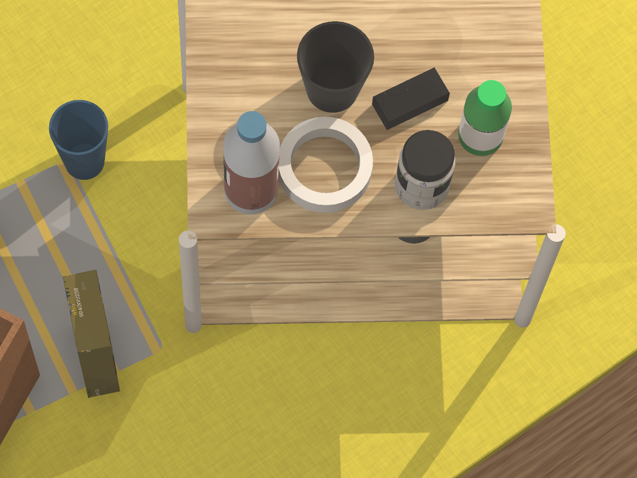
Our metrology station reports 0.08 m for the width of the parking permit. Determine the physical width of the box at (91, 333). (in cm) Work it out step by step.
Distance from the camera ≈ 254.6 cm
Endpoints: (74, 337), (108, 330)
Size in the image = sqrt((108 - 74)^2 + (337 - 330)^2) = 35 px
Focal length ≈ 2250 px
Physical size = distance from the camera * size in the image / focal length = 254.6 * 35 / 2250 = 4.0 cm
